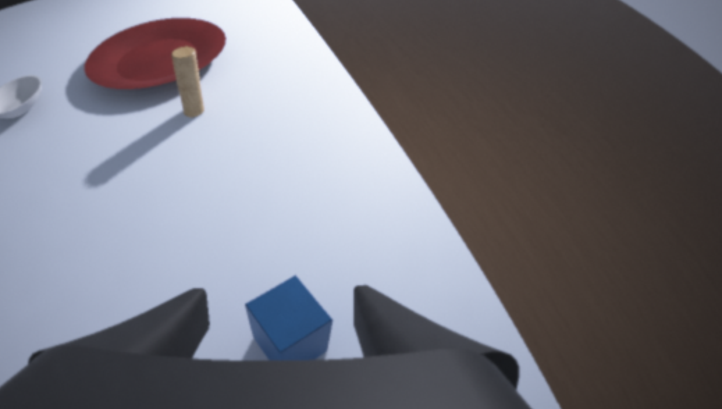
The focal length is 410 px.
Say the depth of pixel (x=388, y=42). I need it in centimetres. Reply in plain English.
Seen from the camera, pixel (x=388, y=42) lies at a depth of 212.8 cm.
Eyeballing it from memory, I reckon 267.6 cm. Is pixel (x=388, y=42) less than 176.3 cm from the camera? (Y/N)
N
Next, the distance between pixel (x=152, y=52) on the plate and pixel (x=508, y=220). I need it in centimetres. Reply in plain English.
The Euclidean distance from pixel (x=152, y=52) on the plate to pixel (x=508, y=220) measures 122.3 cm.
